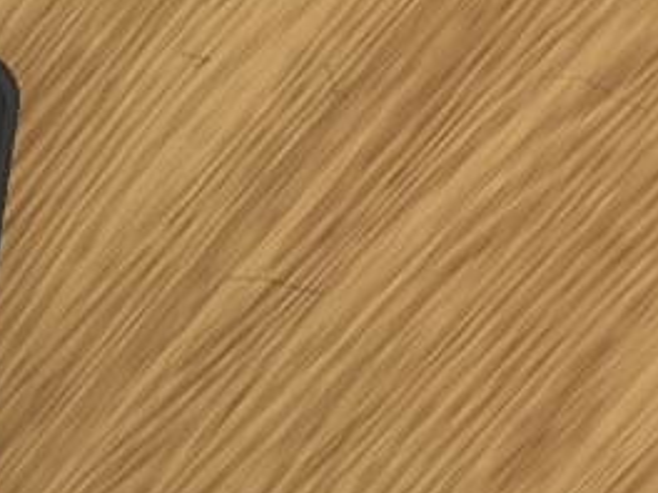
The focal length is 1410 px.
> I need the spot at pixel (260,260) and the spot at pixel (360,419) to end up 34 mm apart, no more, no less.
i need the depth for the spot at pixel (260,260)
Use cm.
28.3 cm
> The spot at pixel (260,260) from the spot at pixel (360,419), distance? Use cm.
4 cm
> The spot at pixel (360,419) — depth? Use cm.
29.2 cm
